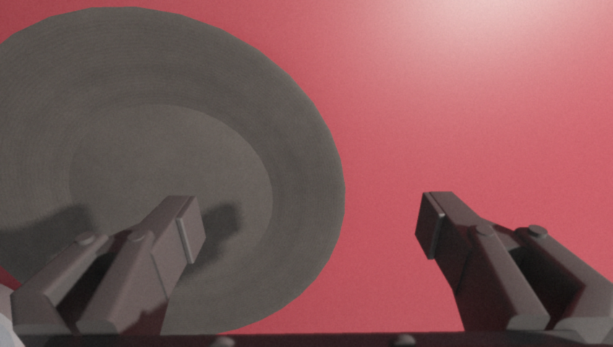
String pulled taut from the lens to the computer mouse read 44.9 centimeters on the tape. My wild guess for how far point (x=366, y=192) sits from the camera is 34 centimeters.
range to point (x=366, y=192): 22 centimeters
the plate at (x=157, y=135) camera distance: 18.2 centimeters
